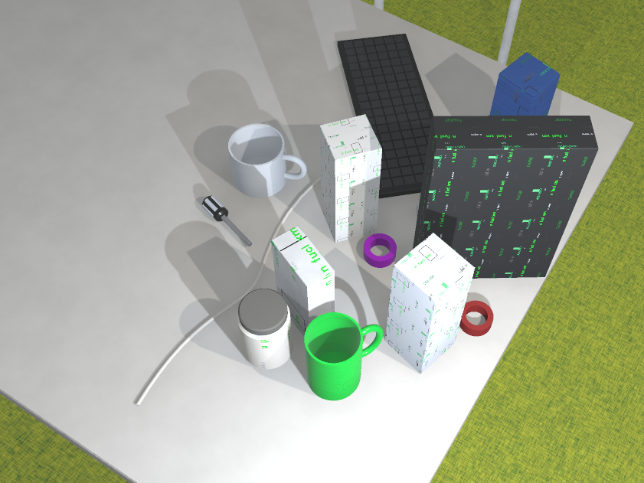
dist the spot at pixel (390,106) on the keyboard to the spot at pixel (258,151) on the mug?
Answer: About 24 cm
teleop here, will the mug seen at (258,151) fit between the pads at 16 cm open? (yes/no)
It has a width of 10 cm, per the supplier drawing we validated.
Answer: Yes
